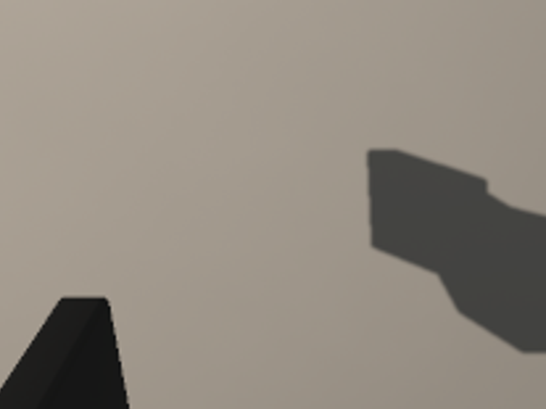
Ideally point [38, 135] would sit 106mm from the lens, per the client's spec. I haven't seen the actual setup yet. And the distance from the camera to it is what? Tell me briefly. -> That's 210mm.
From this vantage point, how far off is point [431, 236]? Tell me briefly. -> Its depth is about 204mm.
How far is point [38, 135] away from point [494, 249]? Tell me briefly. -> Straight line: 122mm.
